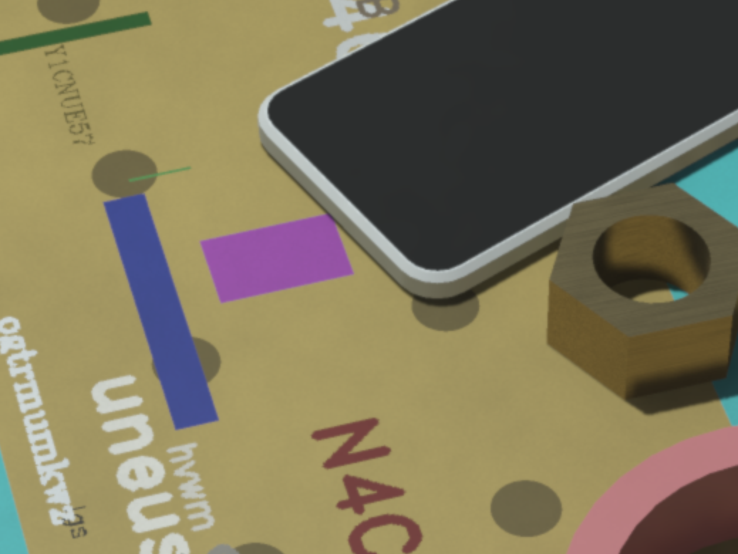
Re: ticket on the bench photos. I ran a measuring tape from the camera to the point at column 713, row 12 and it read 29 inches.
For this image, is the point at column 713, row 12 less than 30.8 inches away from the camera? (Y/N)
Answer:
Y
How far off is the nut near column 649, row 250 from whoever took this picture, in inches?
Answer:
27.2 inches
